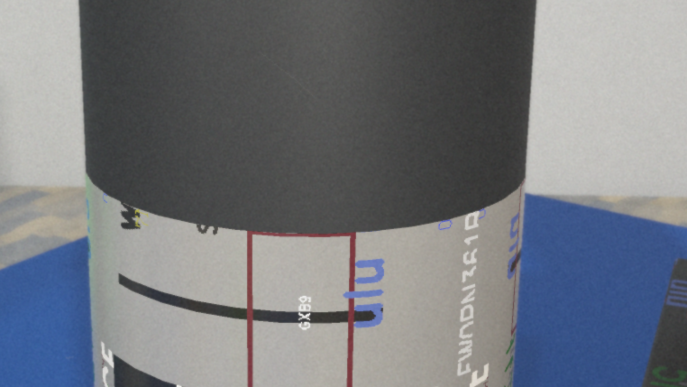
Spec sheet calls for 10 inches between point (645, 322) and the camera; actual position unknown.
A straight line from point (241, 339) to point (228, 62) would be 1.7 inches long.
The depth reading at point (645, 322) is 20.7 inches.
